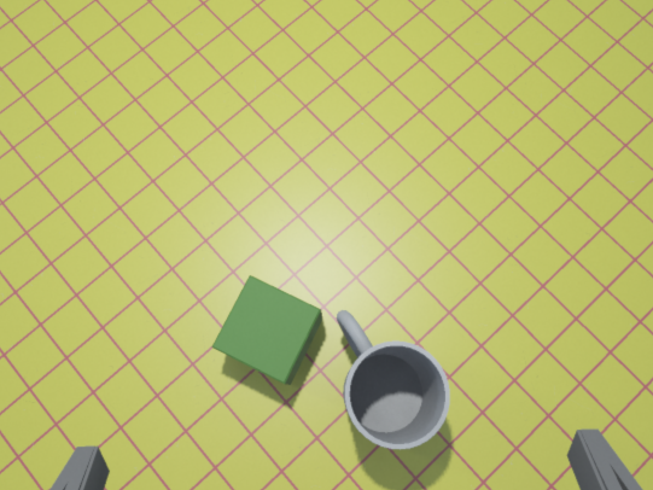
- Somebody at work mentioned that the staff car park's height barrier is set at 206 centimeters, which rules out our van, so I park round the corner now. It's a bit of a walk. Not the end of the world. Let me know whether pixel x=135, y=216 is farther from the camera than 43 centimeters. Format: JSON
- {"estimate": true}
